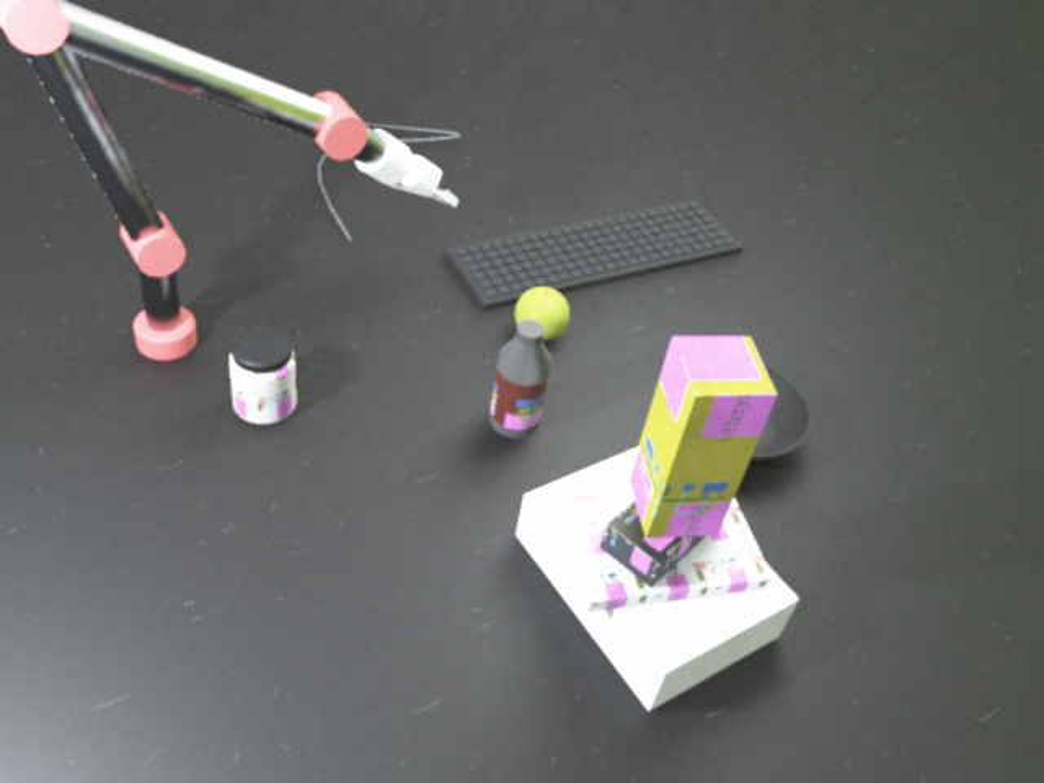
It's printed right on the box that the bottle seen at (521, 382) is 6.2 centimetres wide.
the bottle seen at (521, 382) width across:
6.2 centimetres
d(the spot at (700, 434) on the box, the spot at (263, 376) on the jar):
54.7 centimetres
